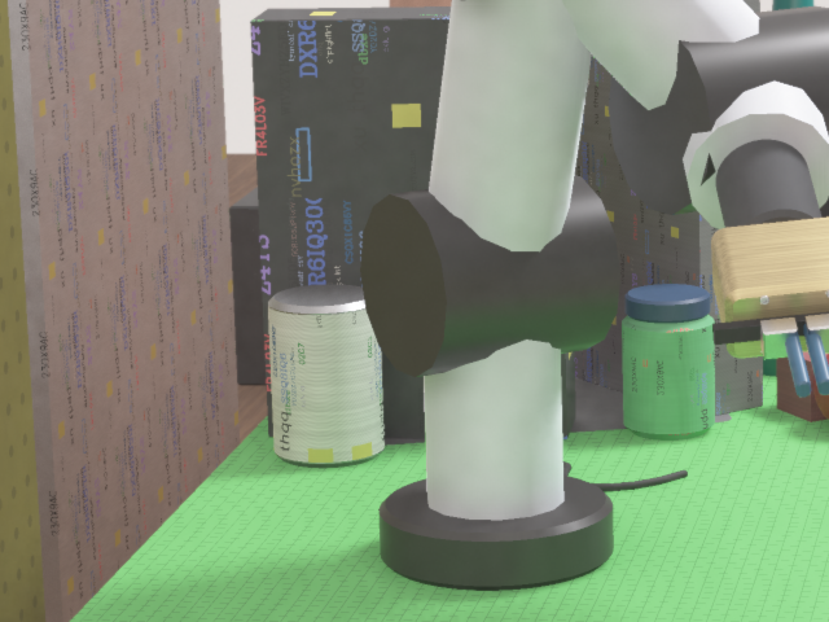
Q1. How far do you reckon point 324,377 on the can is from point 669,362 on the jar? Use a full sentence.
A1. Measured point to point, point 324,377 on the can and point 669,362 on the jar are 0.23m apart.

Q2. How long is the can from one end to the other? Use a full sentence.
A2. The span of the can along its longest direction is 0.12m.

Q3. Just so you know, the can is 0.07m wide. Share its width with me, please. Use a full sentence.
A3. The width of the can is 0.07m.

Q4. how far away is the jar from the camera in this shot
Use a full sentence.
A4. The camera is separated from the jar by 2.05m.

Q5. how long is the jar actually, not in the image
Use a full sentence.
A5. The span of the jar along its longest direction is 0.1m.

